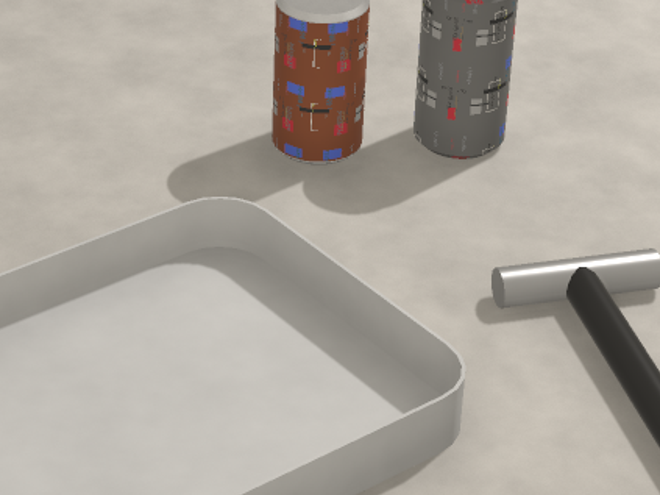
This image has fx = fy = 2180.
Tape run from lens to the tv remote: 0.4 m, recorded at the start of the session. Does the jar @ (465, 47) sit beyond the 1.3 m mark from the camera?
Yes

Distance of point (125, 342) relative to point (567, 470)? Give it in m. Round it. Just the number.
0.3

